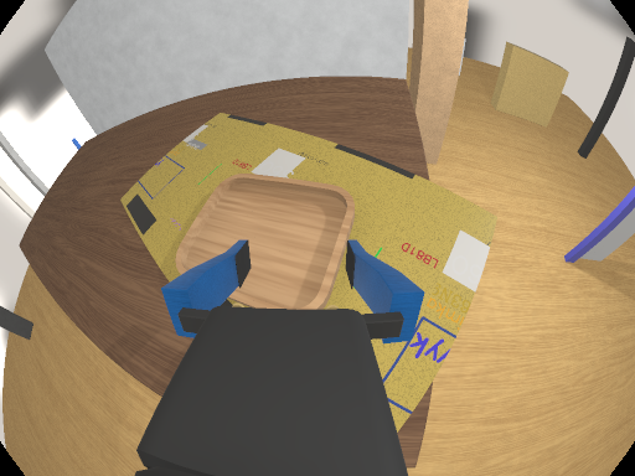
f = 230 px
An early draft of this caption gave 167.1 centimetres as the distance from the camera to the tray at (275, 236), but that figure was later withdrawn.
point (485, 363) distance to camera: 71.3 centimetres
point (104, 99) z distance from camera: 58.1 centimetres
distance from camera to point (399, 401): 13.9 centimetres
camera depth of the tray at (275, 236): 22.7 centimetres
